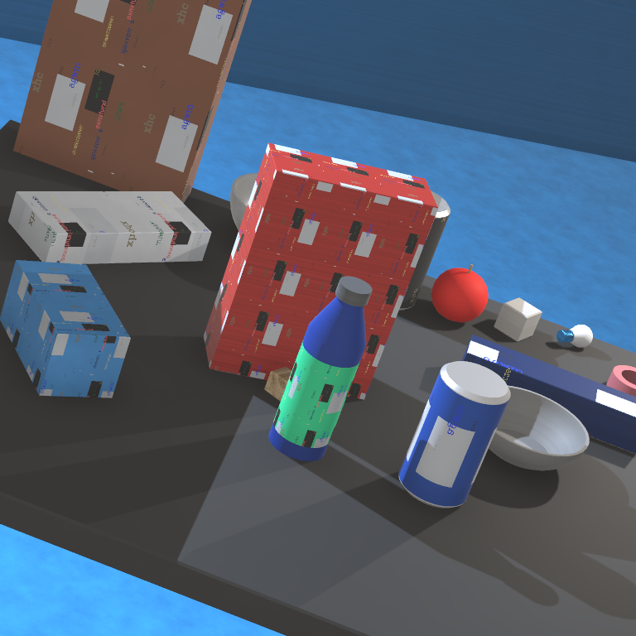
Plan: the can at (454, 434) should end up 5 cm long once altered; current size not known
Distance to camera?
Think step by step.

Real size ≈ 13.4 cm
Opposite edges: (424, 503), (482, 366)
Size in pixels = sqrt((482 - 424)^2 + (503 - 366)^2) = 149 px
Focal length ≈ 1930 px
Depth = focal length * real size / size in pixels = 1930 * 13.4 / 149 = 173.6 cm
